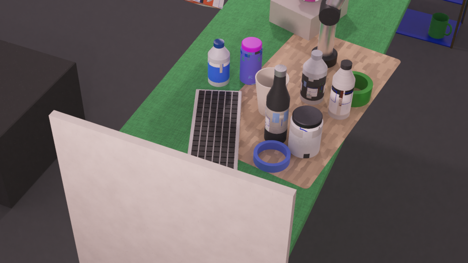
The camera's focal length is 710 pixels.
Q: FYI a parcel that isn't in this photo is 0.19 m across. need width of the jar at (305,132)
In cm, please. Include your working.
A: Distance ≈ 177.7 cm
Opposite edges: (289, 130), (321, 133)
Apparent span = √((321 - 289)² + (133 - 130)²) = 32 px
True span = distance · apparent span / focal length = 177.7 · 32 / 710 = 8.0 cm
